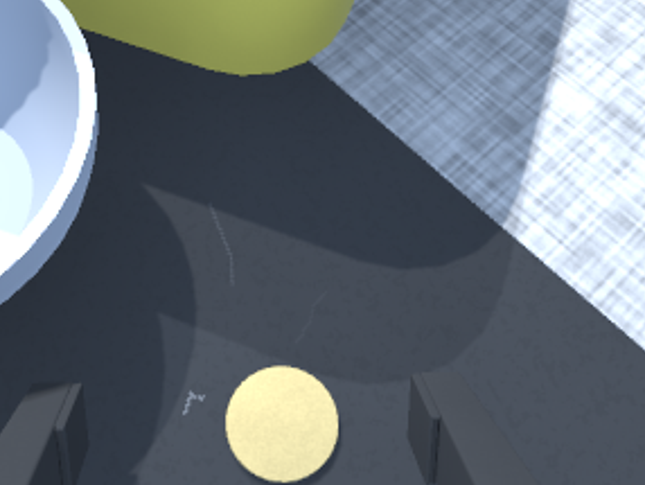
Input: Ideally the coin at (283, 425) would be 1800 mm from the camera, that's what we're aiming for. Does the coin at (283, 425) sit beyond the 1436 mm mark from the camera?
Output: No
